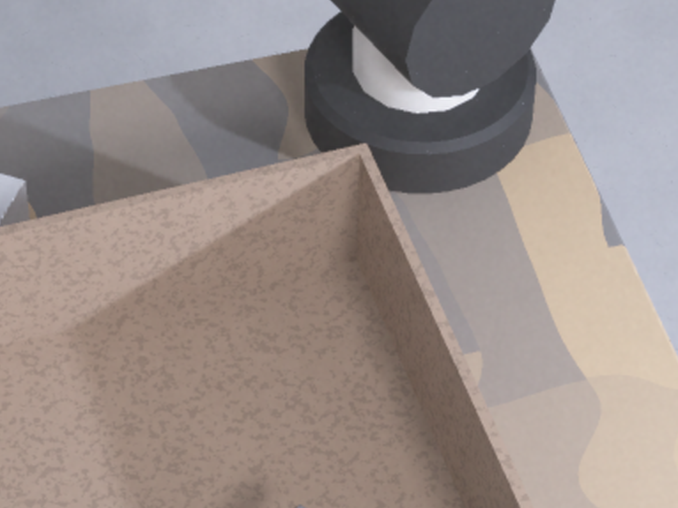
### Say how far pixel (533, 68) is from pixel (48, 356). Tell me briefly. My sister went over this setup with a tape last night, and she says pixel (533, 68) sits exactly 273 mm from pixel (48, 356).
No need to estimate: it's 273 mm.

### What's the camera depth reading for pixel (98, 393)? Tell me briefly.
Depth: 1144 mm.

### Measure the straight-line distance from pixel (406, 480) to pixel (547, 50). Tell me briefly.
1296 mm

